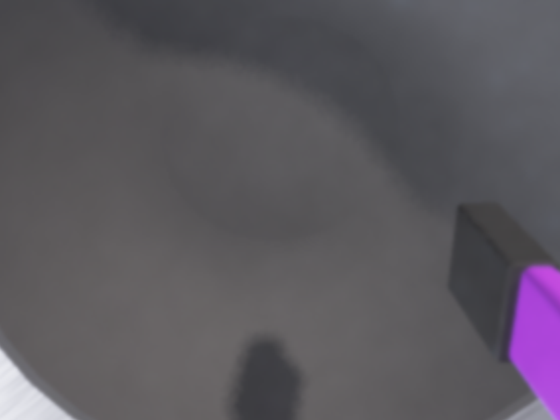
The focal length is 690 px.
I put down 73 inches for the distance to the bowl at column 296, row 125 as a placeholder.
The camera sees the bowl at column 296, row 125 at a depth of 7.2 inches.
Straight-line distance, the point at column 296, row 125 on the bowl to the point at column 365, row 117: 0.7 inches.
